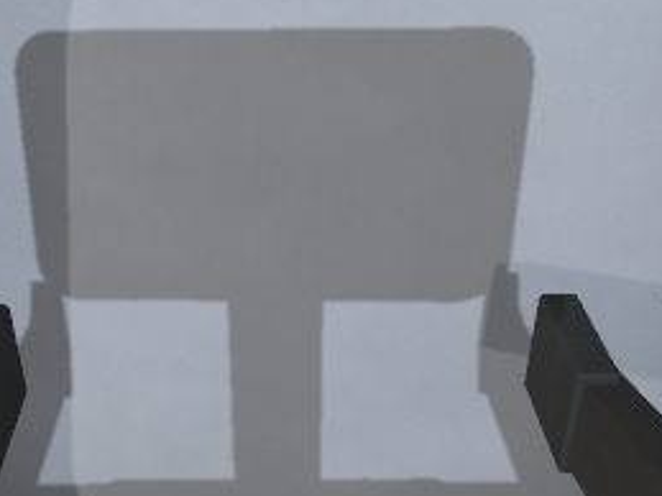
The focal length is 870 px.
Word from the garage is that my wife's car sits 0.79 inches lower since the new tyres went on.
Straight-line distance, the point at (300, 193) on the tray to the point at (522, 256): 2 inches.
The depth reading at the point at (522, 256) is 7 inches.
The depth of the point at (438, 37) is 6 inches.
